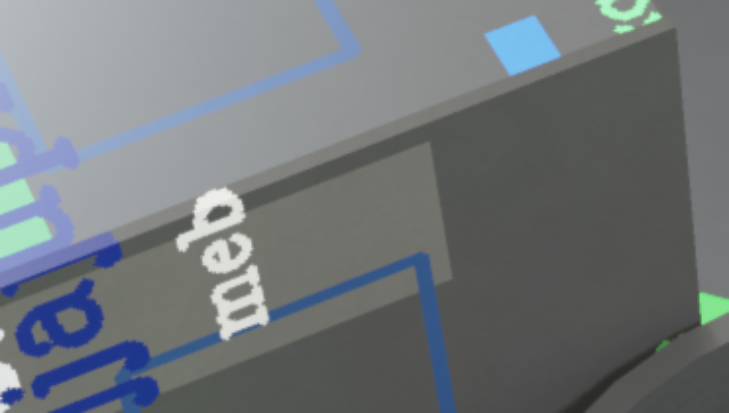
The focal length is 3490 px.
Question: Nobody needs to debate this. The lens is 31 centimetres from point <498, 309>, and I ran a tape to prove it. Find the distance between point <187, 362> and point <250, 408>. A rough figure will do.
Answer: About 1 centimetre.

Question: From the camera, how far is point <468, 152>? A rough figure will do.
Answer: About 29 centimetres.

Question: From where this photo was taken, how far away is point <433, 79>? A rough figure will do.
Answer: About 29 centimetres.

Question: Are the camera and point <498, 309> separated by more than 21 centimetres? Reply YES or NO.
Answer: YES.

